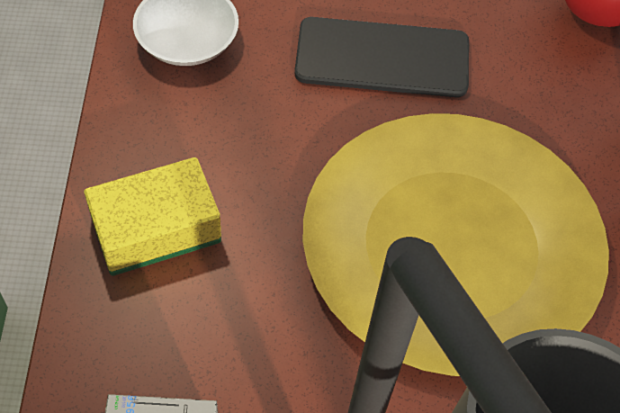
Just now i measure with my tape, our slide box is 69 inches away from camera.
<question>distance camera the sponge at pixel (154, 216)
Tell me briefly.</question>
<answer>The distance between the lens and the sponge at pixel (154, 216) is 27.3 inches.</answer>
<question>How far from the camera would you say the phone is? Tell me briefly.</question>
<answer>Seen from the camera, the phone lies at a depth of 31.9 inches.</answer>
